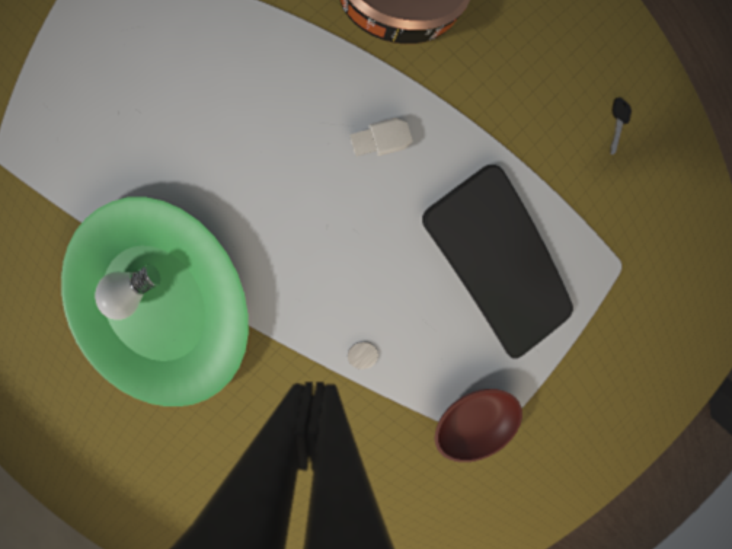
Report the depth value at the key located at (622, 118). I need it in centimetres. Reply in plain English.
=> The camera is 22.5 centimeters from the key located at (622, 118).
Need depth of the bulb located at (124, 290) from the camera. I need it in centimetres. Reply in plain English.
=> It's roughly 20.3 centimeters from the lens.
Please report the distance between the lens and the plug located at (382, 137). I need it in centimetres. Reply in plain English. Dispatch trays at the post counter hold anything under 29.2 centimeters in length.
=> It's roughly 21.3 centimeters from the lens.
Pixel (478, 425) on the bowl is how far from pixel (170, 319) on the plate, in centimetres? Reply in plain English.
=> roughly 27.5 centimeters
